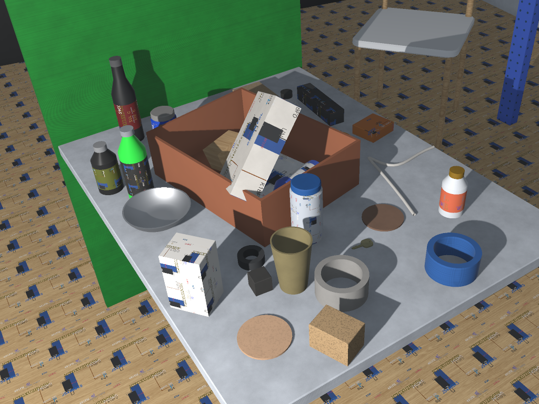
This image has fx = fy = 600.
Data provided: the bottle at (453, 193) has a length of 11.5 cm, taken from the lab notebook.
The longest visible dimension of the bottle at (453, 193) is 11.5 cm.
